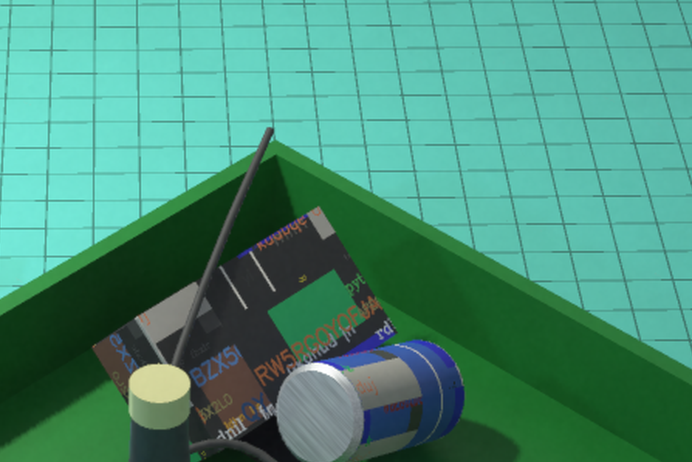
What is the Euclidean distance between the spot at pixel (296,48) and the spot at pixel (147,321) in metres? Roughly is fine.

Estimated: 0.5m.

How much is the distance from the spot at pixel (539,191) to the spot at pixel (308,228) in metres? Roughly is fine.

Close to 0.3m.

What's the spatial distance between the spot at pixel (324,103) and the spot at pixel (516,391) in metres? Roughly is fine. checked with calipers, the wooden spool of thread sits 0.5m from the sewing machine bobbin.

I get 0.4m.

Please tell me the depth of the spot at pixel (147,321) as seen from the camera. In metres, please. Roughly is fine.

The spot at pixel (147,321) sits about 1.6m away.

